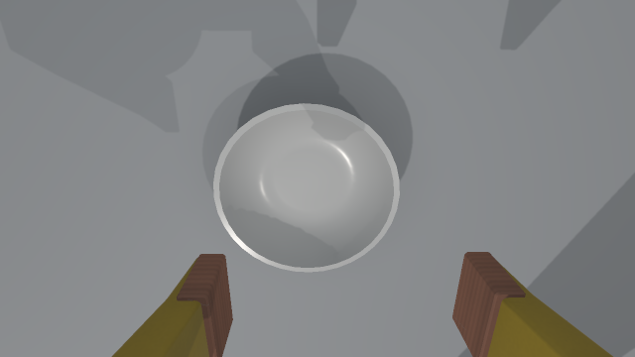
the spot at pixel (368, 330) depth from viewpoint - 24 centimeters
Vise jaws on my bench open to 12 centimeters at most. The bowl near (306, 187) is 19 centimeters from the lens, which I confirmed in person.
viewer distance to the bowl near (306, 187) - 19 centimeters
